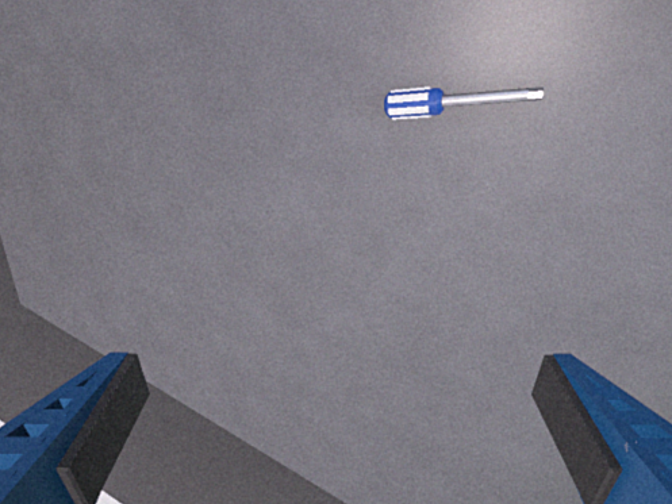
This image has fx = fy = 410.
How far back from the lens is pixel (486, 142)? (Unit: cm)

34cm

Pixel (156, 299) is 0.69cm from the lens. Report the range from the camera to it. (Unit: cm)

I think there's been a mix-up: it looks like 66.3cm, not 0.69cm.

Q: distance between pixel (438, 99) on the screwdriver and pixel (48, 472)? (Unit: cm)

32.1cm

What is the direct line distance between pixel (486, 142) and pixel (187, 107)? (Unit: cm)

31.4cm

